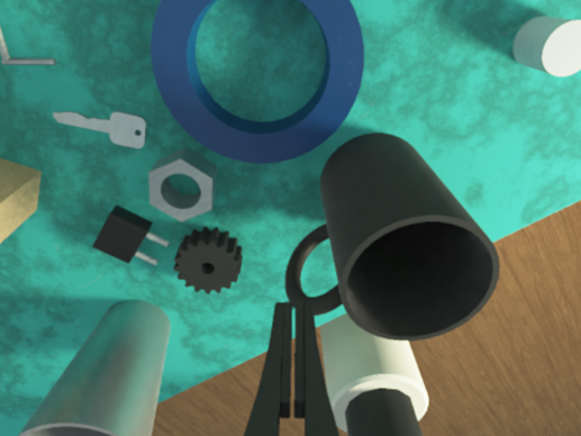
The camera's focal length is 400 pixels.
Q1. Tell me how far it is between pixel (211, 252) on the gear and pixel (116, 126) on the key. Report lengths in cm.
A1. about 10.1cm

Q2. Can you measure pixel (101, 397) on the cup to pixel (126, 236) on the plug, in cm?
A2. about 9.8cm

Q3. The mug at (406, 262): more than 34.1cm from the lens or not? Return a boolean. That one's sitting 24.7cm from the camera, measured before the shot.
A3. false

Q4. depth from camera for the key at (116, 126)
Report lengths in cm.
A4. about 24.7cm

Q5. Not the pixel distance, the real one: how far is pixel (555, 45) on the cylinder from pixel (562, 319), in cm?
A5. about 127.5cm

